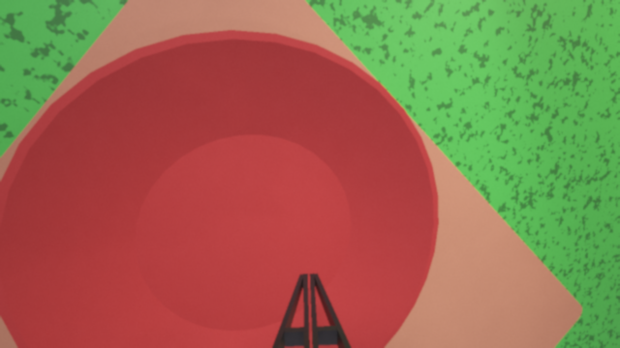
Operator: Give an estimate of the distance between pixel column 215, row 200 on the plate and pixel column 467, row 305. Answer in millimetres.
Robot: ~192 mm
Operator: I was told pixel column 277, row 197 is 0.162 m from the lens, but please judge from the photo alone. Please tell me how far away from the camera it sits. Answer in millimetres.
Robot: ~151 mm
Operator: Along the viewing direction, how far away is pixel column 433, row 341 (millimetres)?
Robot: ~215 mm
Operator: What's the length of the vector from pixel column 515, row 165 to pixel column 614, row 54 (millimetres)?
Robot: ~99 mm
